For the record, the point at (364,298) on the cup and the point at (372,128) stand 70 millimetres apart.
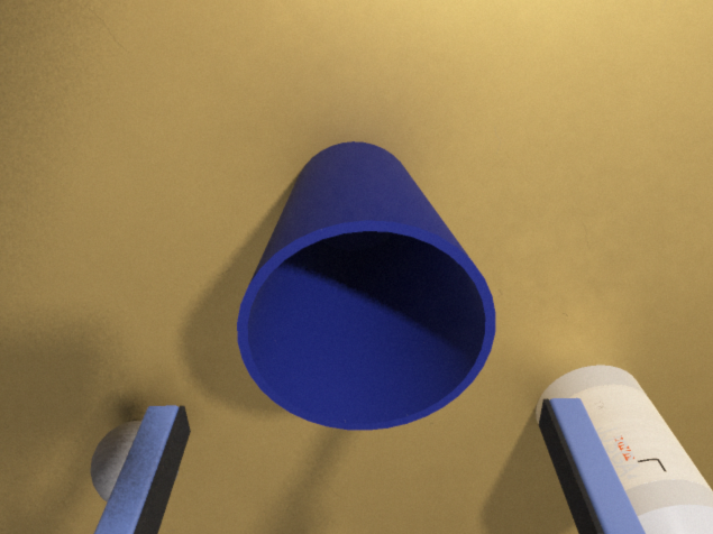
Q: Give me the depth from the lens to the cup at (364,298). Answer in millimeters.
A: 235 millimetres
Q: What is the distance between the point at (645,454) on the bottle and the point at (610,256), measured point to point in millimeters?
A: 90 millimetres
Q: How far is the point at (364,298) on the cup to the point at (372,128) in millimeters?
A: 70 millimetres
